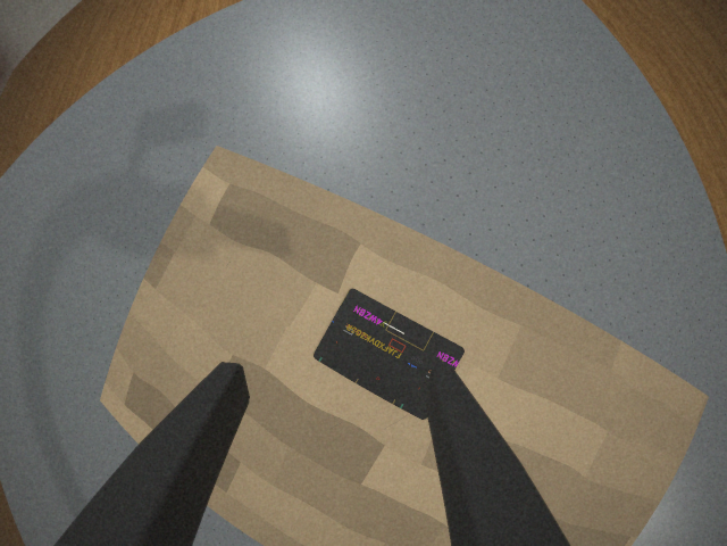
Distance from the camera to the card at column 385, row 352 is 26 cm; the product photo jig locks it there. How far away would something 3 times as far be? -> 78 cm
